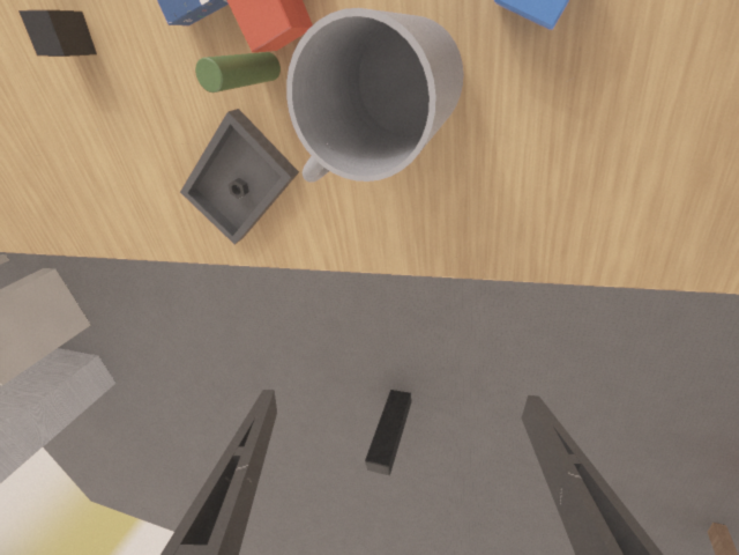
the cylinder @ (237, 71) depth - 0.254 metres.
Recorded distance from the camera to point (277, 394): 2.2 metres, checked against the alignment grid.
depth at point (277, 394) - 2.2 metres.
